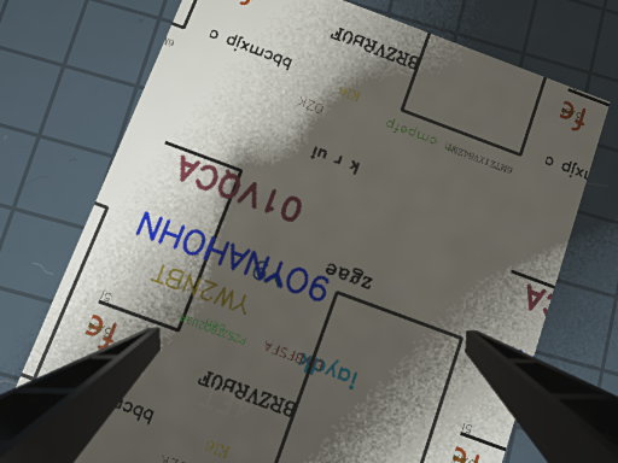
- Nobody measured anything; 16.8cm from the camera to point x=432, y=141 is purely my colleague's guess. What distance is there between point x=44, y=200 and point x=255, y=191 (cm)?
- 9.4cm
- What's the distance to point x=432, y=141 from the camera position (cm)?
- 17.6cm
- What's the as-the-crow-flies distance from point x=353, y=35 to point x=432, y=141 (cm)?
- 6.4cm
